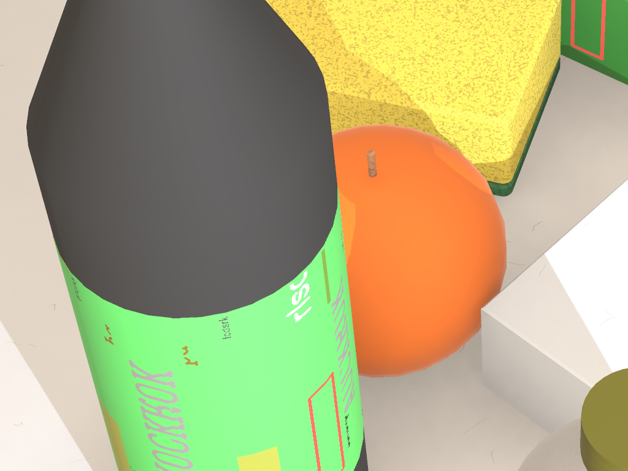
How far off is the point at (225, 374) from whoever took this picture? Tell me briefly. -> 55.2 centimetres from the camera.
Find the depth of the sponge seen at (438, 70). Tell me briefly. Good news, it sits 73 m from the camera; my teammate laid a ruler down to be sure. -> That 73 m doesn't fit this picture. I'd estimate 73 centimetres.
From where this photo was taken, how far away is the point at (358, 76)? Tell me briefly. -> 73.1 centimetres, roughly.
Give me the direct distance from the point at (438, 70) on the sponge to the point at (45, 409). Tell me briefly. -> 17.8 centimetres or so.
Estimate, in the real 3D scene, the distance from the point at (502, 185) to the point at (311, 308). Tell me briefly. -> Somewhere around 20.1 centimetres.
